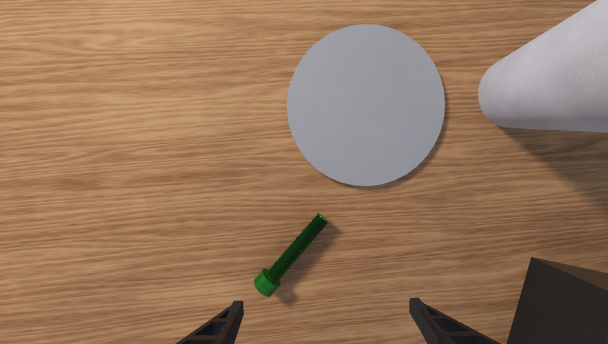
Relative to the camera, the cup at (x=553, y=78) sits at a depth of 0.125 metres.
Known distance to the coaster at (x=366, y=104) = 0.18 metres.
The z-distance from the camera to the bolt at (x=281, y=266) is 0.177 metres.
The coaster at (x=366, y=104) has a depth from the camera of 0.18 metres.
